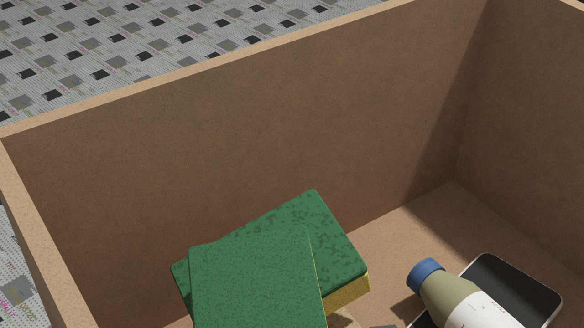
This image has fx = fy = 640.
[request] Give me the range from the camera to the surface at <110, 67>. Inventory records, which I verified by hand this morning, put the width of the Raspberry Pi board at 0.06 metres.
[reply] The surface at <110, 67> has a depth from the camera of 2.05 metres.
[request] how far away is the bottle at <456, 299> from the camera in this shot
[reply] The bottle at <456, 299> has a depth from the camera of 0.47 metres.
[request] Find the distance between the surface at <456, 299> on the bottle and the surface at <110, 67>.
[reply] The straight-line distance between the surface at <456, 299> on the bottle and the surface at <110, 67> is 1.78 metres.
